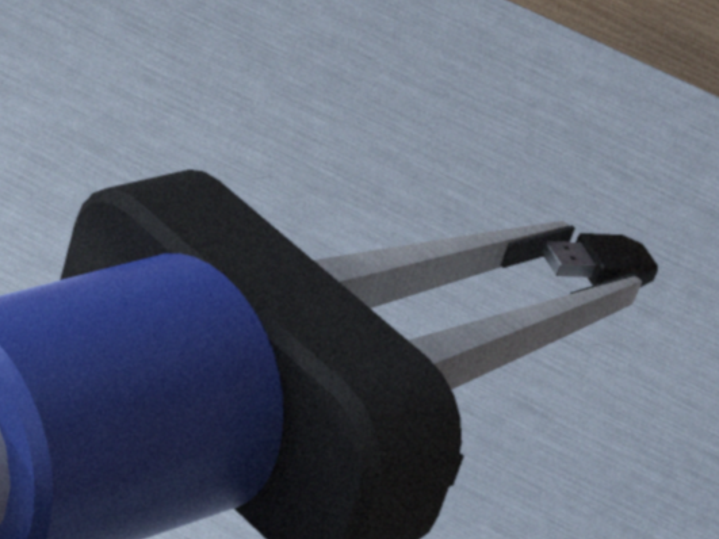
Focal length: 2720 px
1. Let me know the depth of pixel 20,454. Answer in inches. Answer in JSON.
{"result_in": 25}
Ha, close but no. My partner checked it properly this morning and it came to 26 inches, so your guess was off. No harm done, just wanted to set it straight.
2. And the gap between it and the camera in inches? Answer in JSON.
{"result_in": 26}
